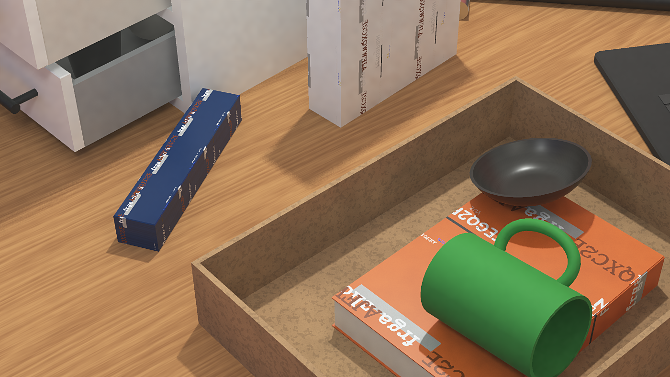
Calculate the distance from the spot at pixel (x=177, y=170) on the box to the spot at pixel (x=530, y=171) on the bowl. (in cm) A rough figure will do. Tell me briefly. I get 34 cm.
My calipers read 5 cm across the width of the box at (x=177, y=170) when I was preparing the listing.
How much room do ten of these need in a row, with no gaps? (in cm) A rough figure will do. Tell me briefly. That comes to 50 cm.
